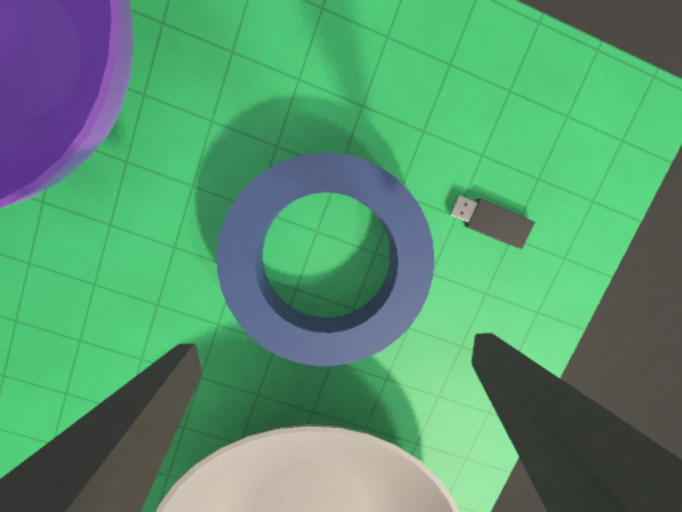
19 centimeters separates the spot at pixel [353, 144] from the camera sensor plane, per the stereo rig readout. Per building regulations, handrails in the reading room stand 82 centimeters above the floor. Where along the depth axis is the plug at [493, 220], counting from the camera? 19.4 centimeters
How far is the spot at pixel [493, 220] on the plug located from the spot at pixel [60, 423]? 29.3 centimeters
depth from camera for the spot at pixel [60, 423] 21.3 centimeters
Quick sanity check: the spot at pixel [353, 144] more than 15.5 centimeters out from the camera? Yes
